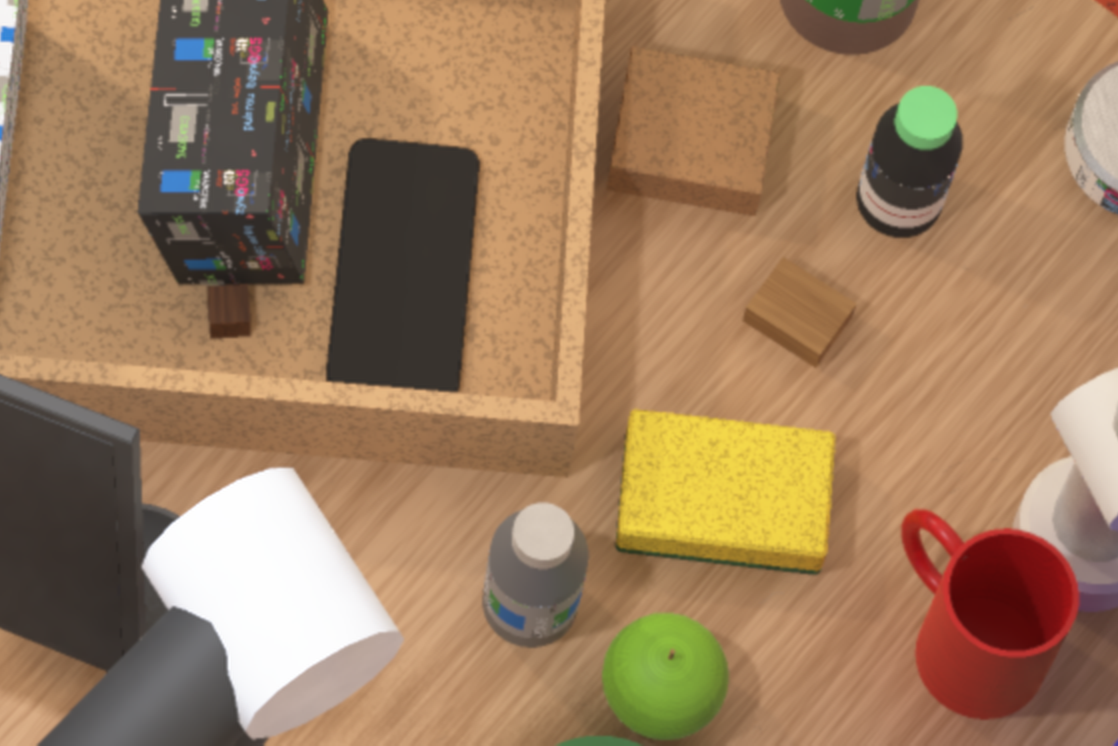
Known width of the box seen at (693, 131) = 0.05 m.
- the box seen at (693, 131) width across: 0.05 m
